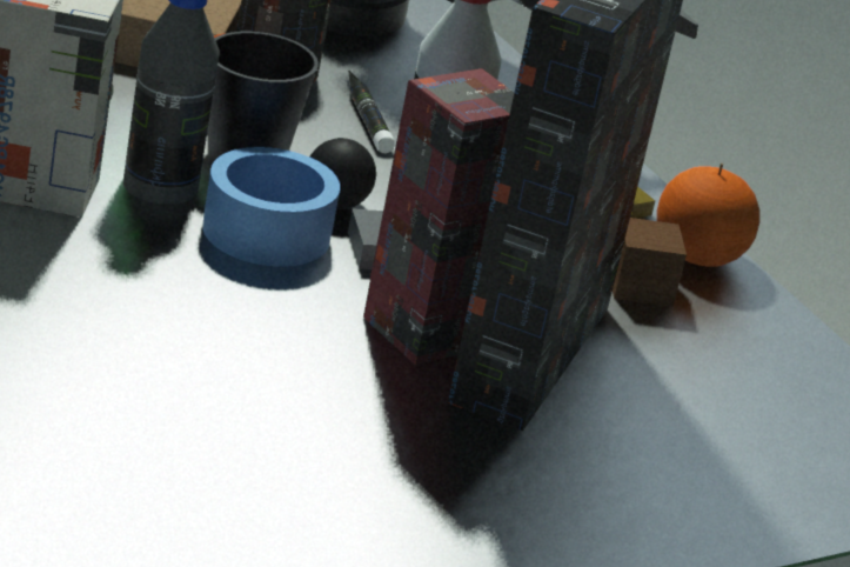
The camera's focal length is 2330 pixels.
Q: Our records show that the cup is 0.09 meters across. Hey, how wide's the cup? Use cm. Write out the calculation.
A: Actual span = 9.0 cm (as stated)
So the width is 9.0 cm.
